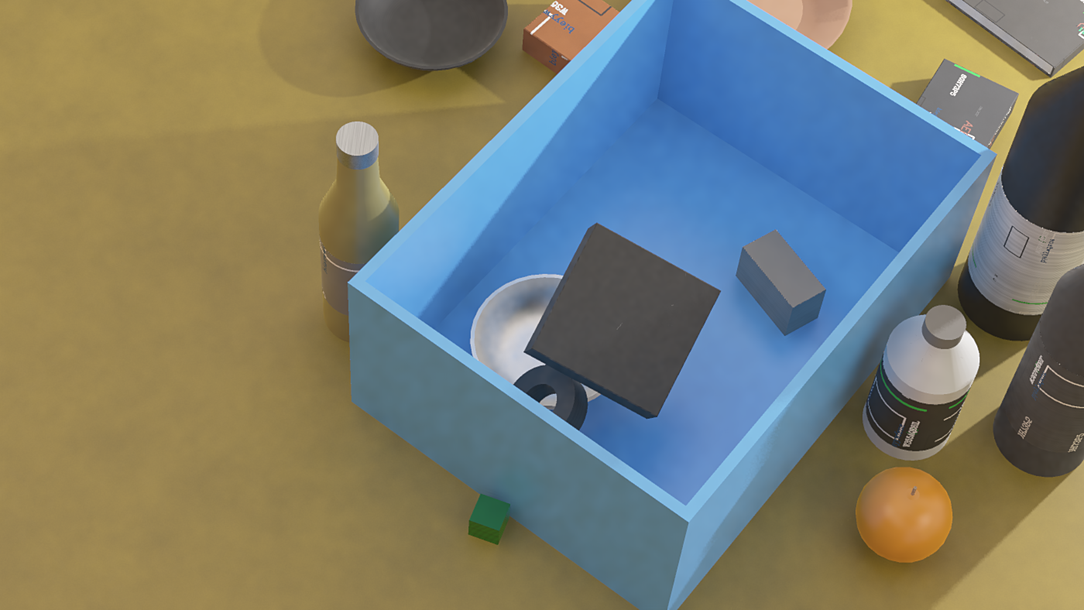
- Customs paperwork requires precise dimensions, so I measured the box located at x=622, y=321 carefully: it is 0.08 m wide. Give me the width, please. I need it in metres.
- 0.08 m
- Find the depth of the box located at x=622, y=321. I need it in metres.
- Depth: 1.21 m.
